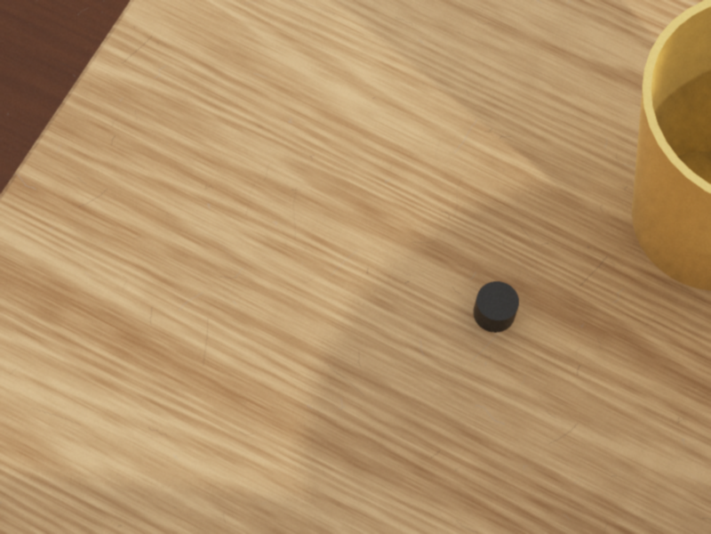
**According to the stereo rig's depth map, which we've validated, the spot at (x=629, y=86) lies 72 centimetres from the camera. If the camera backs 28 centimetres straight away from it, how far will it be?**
Going by the figure you gave, it's 100 centimetres.

